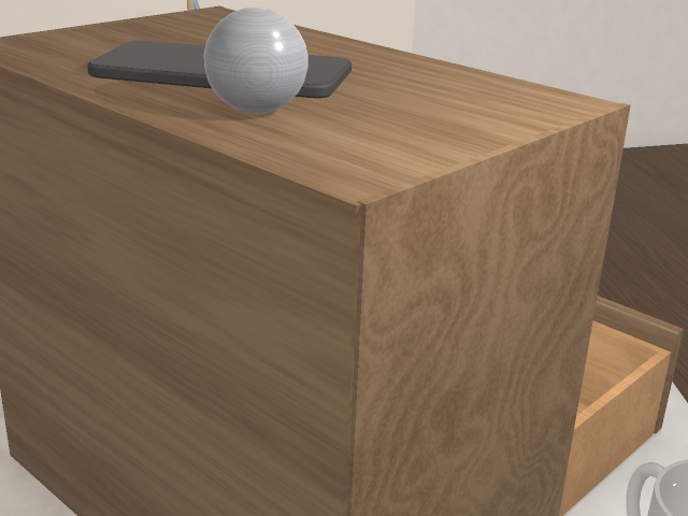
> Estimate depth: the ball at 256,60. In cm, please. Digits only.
48.2
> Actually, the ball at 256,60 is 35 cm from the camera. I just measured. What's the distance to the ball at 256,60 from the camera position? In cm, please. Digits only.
35
